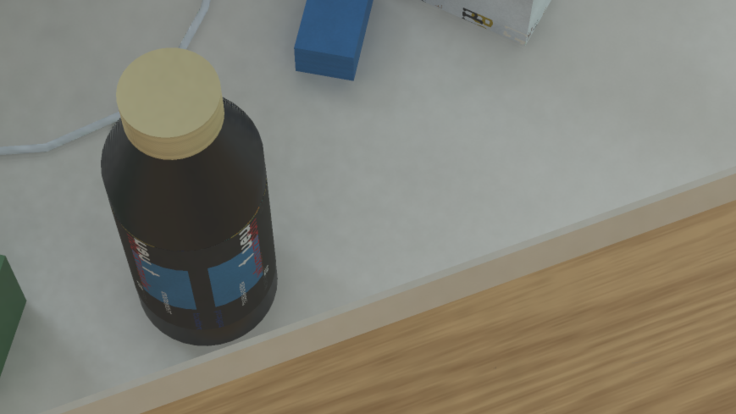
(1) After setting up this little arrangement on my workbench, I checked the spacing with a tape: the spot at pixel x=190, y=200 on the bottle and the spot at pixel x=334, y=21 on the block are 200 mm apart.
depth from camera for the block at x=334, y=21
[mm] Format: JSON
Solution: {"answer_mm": 778}
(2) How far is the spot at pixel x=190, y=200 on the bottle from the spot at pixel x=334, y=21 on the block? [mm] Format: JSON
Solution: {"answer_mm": 200}
